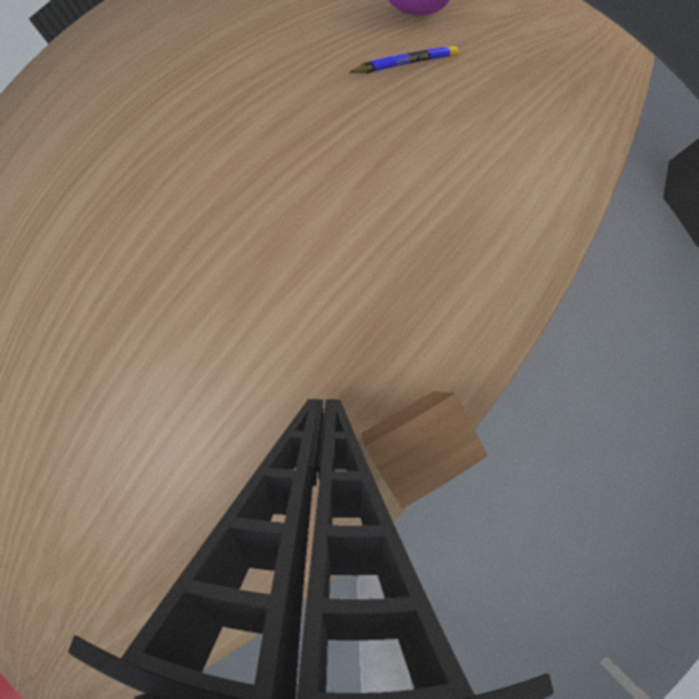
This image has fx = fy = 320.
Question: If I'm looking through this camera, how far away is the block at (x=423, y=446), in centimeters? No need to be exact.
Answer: 11 cm

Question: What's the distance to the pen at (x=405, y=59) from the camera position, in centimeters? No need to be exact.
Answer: 17 cm

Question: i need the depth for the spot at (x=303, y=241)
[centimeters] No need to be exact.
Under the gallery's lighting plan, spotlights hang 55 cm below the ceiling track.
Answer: 16 cm

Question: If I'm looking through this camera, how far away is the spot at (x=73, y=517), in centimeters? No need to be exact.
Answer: 14 cm

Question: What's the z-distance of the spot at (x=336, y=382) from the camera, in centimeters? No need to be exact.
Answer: 15 cm

